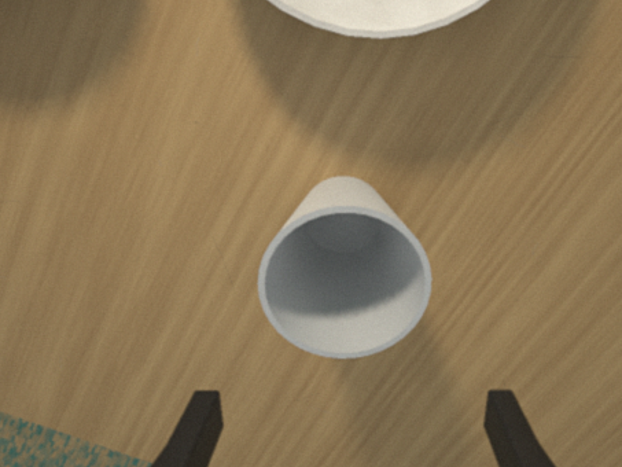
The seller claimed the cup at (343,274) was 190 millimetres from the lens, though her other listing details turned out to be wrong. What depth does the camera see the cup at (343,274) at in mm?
~259 millimetres
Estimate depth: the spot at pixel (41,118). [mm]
~264 millimetres
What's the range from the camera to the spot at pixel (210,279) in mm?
~298 millimetres
